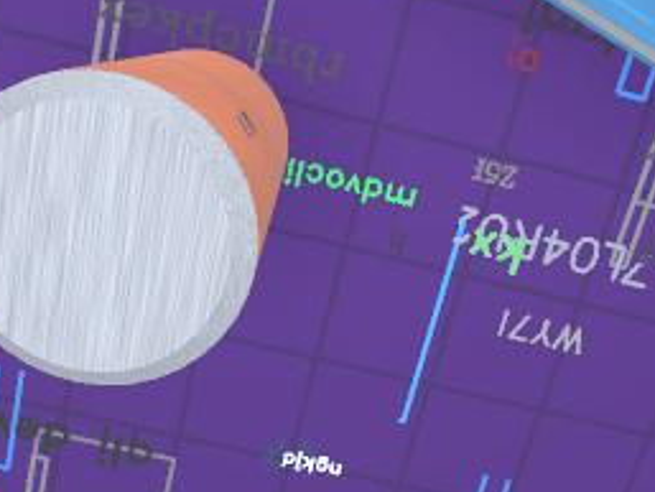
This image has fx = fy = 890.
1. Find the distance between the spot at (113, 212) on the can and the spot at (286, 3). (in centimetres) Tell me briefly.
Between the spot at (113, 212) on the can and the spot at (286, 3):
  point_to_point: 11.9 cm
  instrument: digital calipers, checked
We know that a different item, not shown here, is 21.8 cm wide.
The answer is 11.9 cm.
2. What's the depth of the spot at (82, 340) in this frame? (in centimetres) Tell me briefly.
Depth: 12.5 cm.
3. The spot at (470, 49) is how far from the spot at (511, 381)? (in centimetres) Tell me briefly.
Straight line: 9.1 cm.
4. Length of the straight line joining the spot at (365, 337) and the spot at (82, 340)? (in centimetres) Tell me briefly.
12.9 cm
